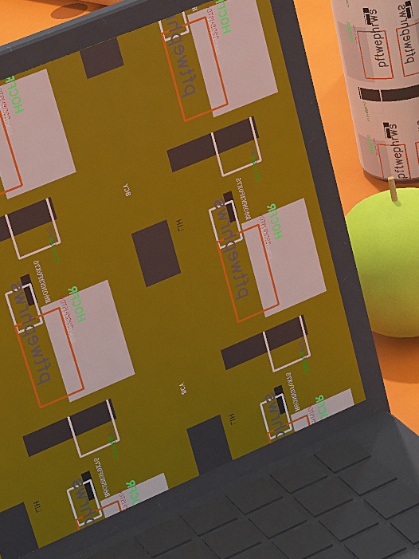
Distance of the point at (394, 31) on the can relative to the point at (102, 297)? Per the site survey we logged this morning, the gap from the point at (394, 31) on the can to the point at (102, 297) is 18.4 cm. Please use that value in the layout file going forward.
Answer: 18.4 cm
